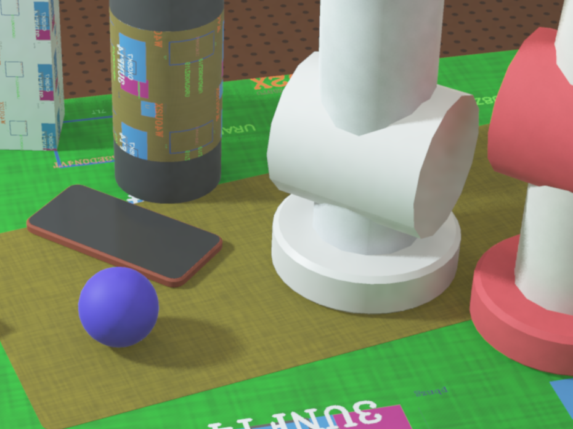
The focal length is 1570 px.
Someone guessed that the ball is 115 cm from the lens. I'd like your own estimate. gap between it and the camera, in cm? 108.3
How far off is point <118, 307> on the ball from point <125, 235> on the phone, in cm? 14.3
